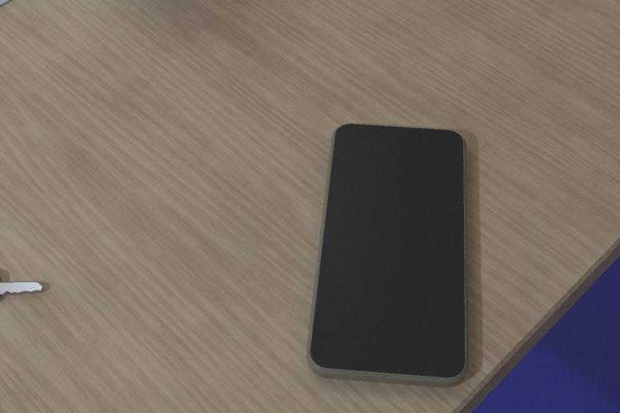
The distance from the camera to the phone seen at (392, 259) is 409 millimeters.
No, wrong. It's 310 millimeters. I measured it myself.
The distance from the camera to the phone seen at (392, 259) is 310 millimeters.
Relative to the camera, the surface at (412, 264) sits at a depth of 308 millimeters.
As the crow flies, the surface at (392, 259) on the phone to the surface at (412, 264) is 8 millimeters.
